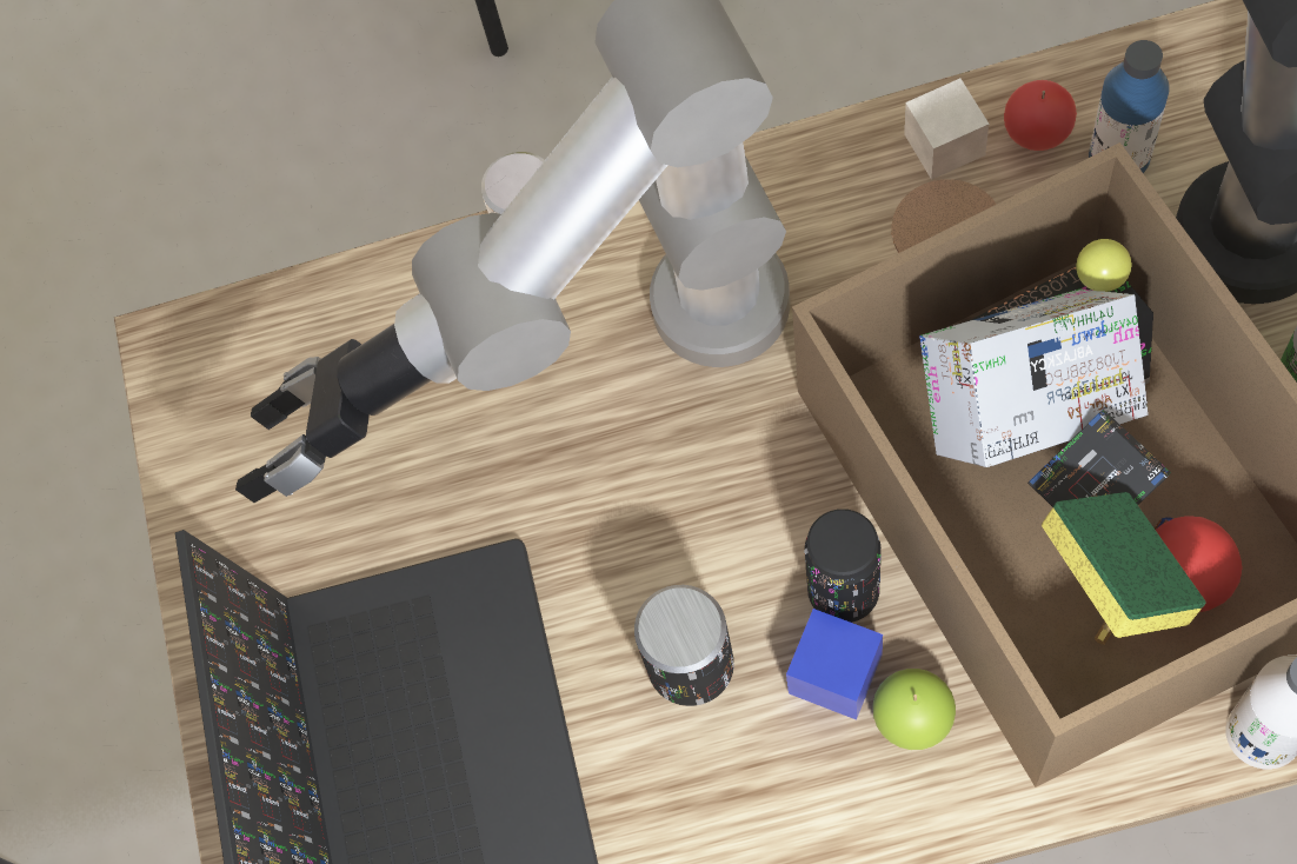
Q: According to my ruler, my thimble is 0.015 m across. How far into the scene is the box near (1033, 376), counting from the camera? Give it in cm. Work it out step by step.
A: Physical size: about 11.3 cm
Opposite edges: (1015, 307), (1055, 444)
Apparent size = sqrt((1055 - 1015)^2 + (444 - 307)^2) = 143 px
Focal length: about 1910 px
Distance = focal length * physical size / apparent size = 1910 * 11.3 / 143 = 150.9 cm
